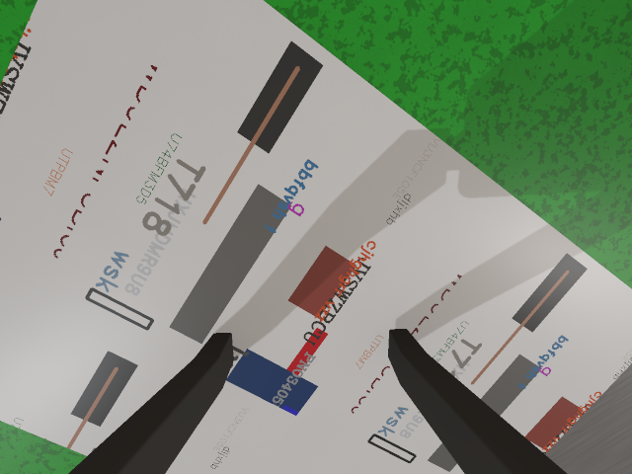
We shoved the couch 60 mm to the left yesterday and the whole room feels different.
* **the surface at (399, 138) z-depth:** 117 mm
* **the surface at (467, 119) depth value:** 117 mm
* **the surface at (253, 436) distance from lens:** 144 mm
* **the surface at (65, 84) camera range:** 105 mm
